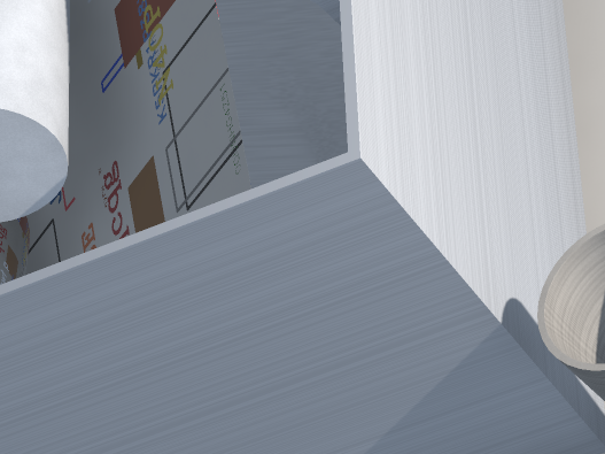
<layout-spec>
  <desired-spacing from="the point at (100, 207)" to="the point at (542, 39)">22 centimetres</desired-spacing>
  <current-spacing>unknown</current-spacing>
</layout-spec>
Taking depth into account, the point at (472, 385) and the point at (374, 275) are 8 centimetres apart.
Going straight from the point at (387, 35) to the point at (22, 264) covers 24 centimetres.
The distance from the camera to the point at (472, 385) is 171 centimetres.
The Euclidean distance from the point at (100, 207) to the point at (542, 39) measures 21 centimetres.
